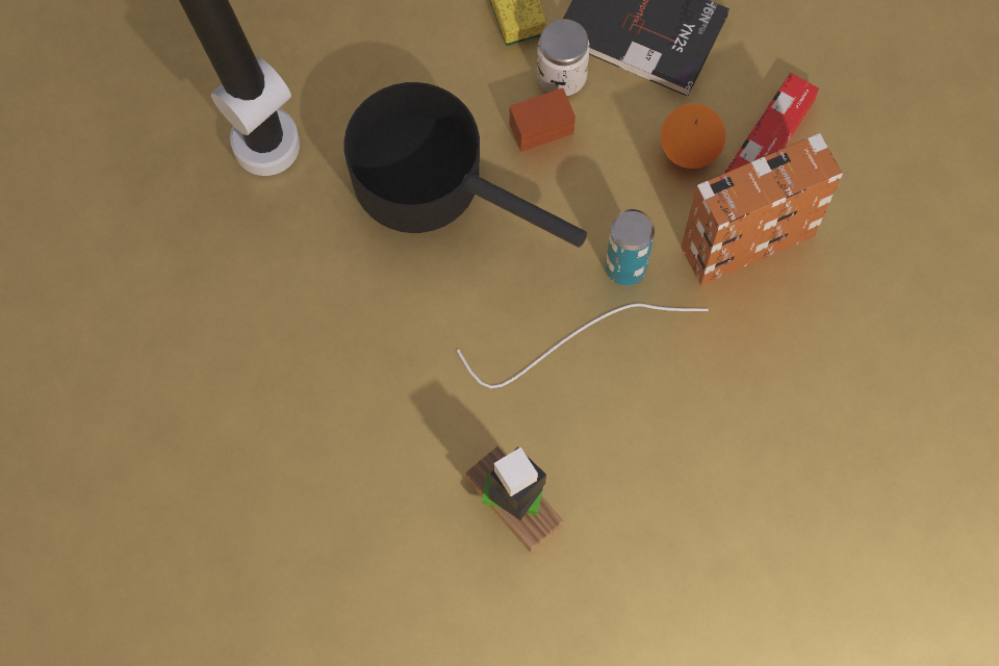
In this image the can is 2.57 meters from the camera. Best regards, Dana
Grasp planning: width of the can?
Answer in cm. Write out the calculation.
Depth ≈ 257.0 cm (as stated)
Edge pixels: (609, 244), (650, 250)
Apparent size = sqrt((650 - 609)^2 + (250 - 244)^2) = 41 px
Focal length ≈ 1770 px
Actual size = depth * apparent size / focal length = 257.0 * 41 / 1770 = 6.0 cm
